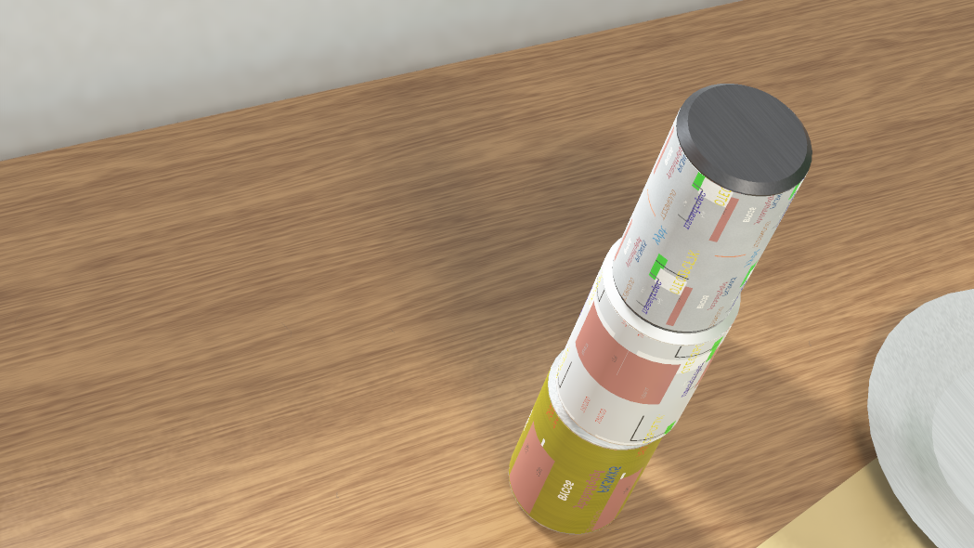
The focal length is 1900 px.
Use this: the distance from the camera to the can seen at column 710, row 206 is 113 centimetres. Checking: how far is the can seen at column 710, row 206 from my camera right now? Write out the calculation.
Depth ≈ 113.0 cm (from the question)
There's nothing to calculate: the depth is 113.0 cm.
